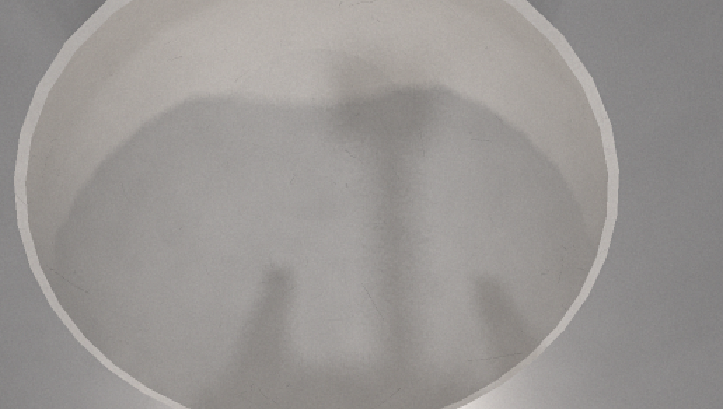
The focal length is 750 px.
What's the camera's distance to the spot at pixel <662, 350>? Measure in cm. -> Roughly 34.2 cm.
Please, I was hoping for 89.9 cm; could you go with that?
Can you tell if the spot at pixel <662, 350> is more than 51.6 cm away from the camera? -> No.
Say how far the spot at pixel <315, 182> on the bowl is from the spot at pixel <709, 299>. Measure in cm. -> Roughly 18 cm.
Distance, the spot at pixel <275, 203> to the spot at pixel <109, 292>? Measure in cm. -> Roughly 7 cm.
